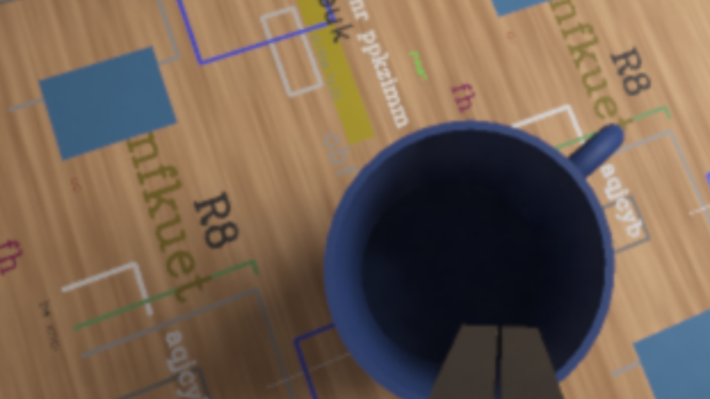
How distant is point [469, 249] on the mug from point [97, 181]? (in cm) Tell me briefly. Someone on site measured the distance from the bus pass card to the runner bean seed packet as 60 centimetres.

Somewhere around 17 cm.

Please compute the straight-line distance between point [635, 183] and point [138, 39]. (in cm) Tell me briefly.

About 24.8 cm apart.

